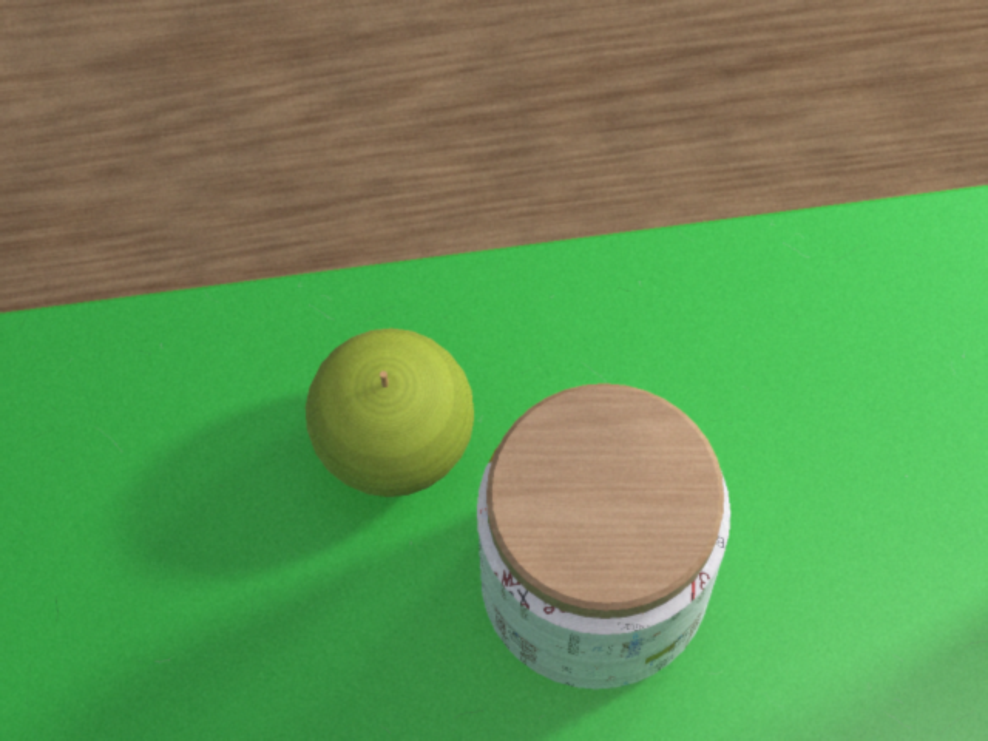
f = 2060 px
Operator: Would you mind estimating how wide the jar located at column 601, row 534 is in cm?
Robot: I'd estimate 8.4 centimetres.
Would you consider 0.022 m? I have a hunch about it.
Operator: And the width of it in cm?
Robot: 8.4 centimetres wide.
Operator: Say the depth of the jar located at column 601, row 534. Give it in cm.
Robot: Maybe 68.2 centimetres.
